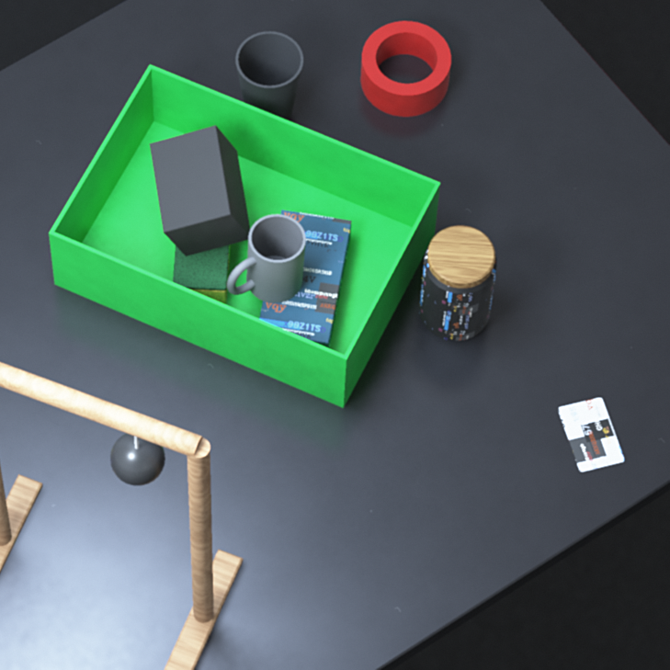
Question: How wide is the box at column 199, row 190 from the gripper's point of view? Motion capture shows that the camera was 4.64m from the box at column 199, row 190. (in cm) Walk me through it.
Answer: Depth = 464.0 cm, as given
Endpoints: (158, 197), (241, 183)
Size in the image = sqrt((241 - 158)^2 + (197 - 183)^2) = 84 px
Focal length: about 3020 px
Physical size = depth * size in the image / focal length = 464.0 * 84 / 3020 = 12.9 cm
